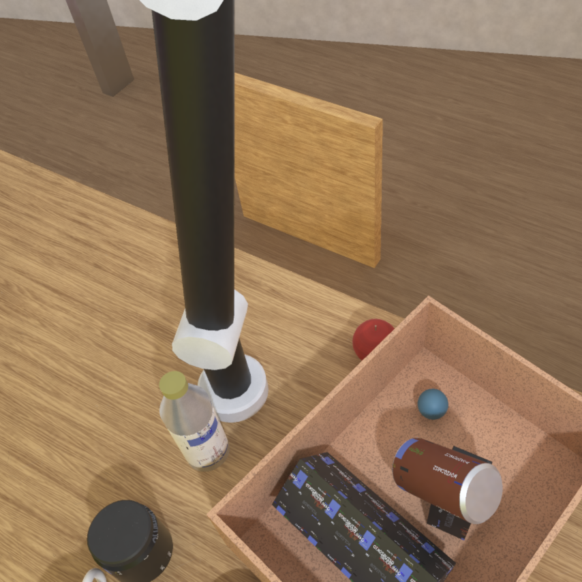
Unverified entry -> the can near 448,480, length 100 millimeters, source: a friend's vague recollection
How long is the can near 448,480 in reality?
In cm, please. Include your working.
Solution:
Depth ~ 71.6 cm
Edge pixels: (397, 453), (499, 502)
Size in the image = sqrt((499 - 397)**2 + (502 - 453)**2) = 113 px
Focal length ~ 620 px
Real size = depth * size in the image / focal length = 71.6 * 113 / 620 = 13.0 cm
